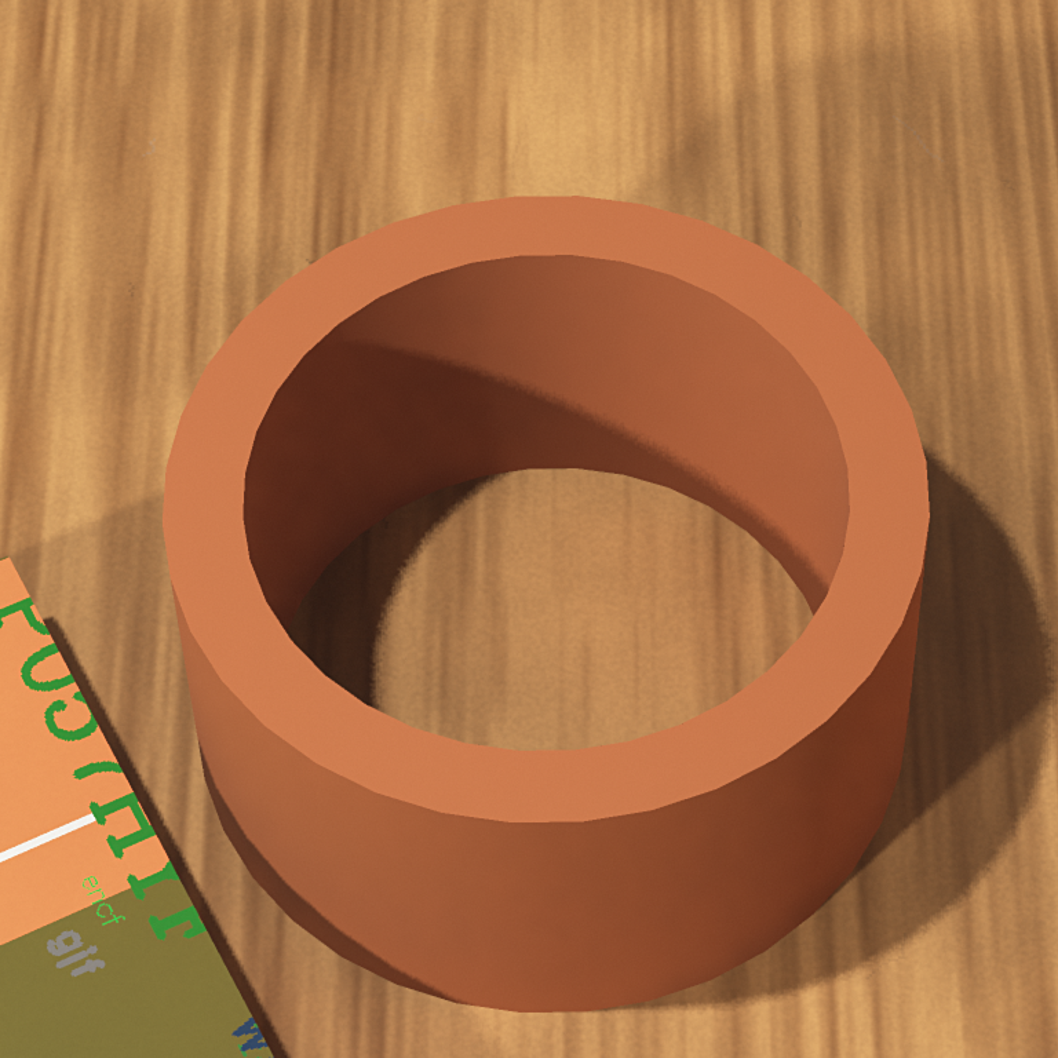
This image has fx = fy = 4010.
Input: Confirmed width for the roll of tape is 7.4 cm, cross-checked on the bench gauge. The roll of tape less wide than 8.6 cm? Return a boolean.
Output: true
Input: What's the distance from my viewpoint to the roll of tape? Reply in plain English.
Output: In camera coordinates, the roll of tape has a depth of 43.2 cm.
